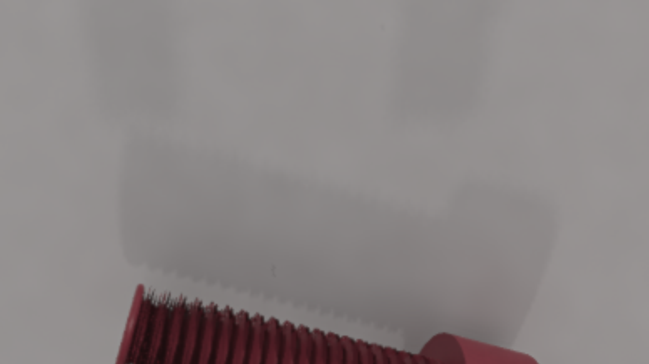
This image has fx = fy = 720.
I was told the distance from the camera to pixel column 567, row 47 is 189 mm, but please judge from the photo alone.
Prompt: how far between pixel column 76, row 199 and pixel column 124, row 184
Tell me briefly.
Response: Straight line: 11 mm.

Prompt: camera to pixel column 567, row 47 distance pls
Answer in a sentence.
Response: It's roughly 133 mm from the lens.

